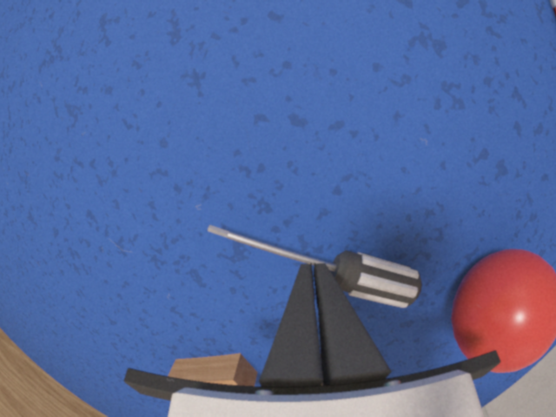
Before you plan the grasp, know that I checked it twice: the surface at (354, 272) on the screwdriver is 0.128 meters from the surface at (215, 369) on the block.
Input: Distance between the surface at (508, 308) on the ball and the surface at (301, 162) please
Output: 0.114 meters.
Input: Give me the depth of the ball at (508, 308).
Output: 0.075 meters.
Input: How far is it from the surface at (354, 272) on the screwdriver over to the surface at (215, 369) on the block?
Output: 0.128 meters.
